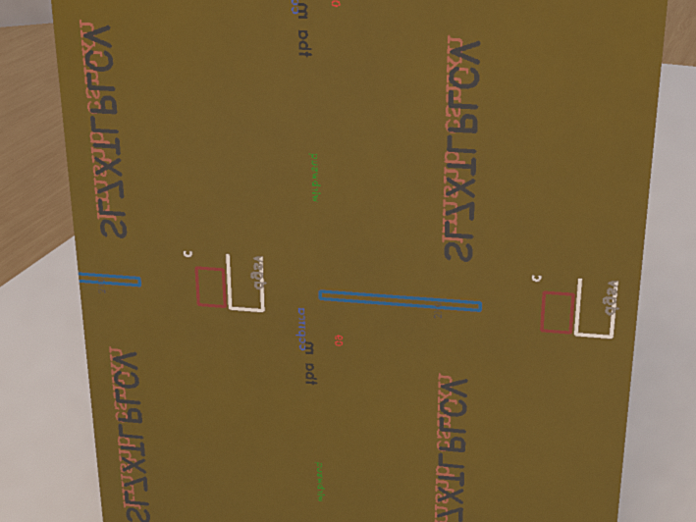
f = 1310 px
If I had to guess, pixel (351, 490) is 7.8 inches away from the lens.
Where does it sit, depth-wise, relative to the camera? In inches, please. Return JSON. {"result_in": 9.3}
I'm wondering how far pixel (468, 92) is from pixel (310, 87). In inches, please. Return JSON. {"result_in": 1}
